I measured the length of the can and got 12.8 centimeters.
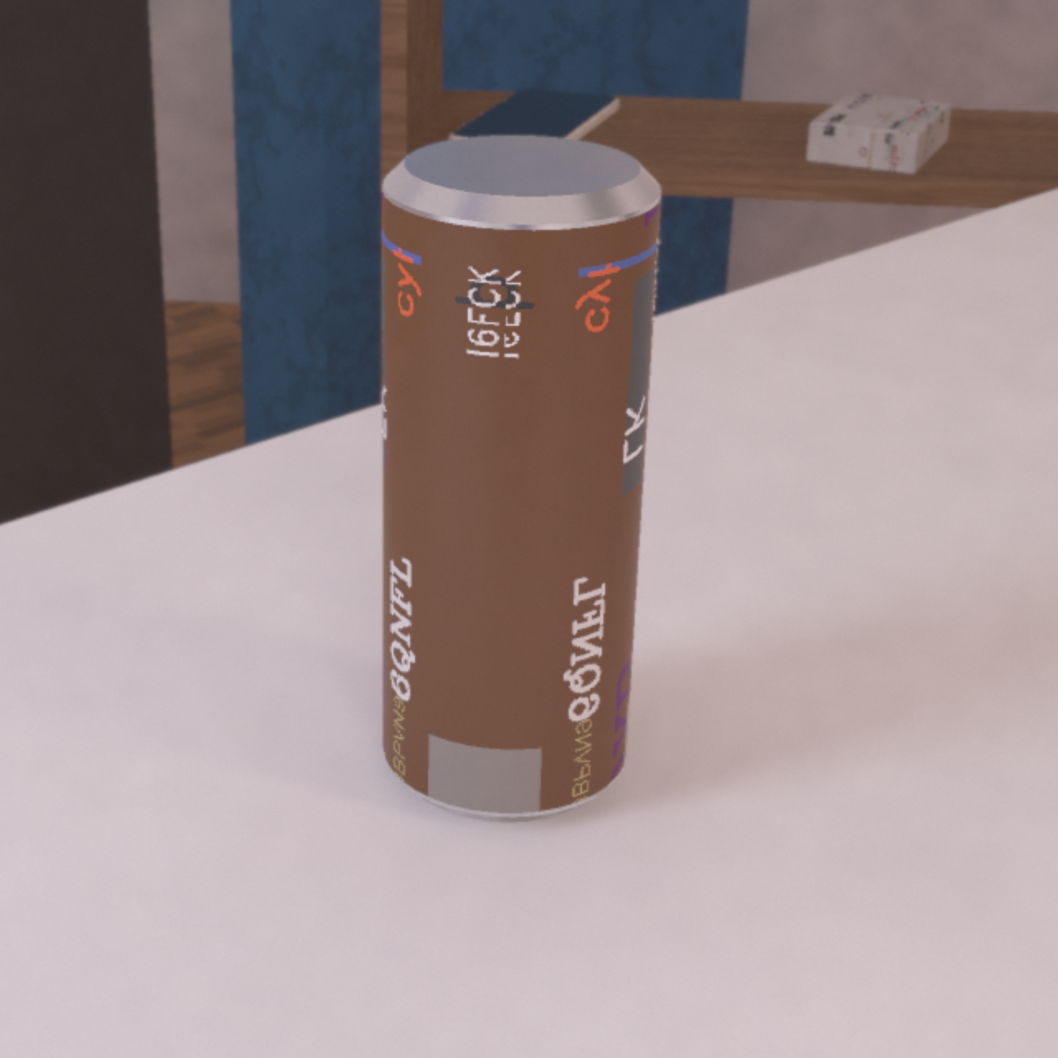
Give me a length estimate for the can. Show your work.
Real span ≈ 12.8 cm (your figure)
Answer: 12.8 cm
